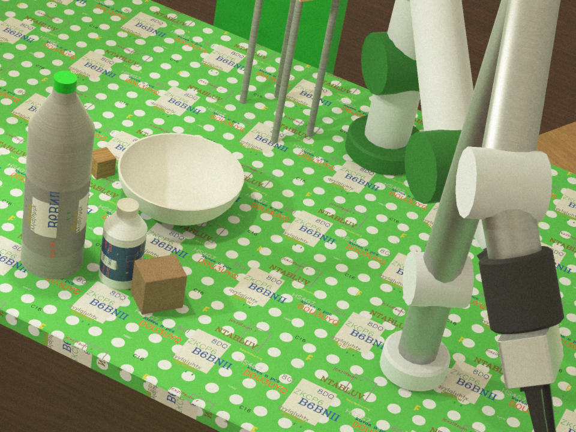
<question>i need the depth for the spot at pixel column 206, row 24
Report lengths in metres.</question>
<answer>2.73 m</answer>
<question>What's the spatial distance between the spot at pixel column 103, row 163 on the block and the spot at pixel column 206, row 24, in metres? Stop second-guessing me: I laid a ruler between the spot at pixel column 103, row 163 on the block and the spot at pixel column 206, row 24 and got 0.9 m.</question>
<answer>0.9 m</answer>
